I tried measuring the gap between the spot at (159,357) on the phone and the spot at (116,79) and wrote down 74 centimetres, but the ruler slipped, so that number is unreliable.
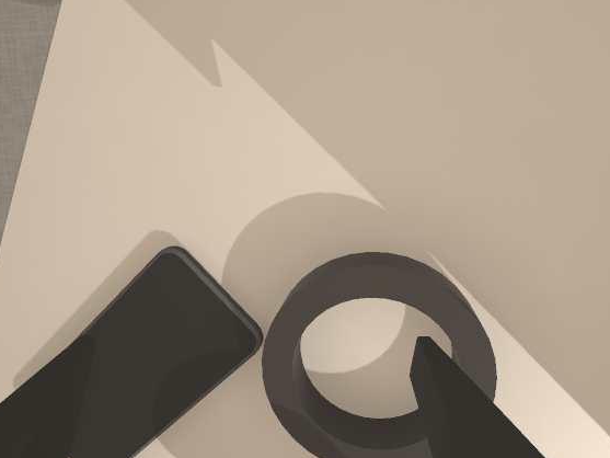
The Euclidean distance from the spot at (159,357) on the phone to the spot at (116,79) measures 14.4 centimetres.
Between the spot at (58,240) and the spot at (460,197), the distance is 21 centimetres.
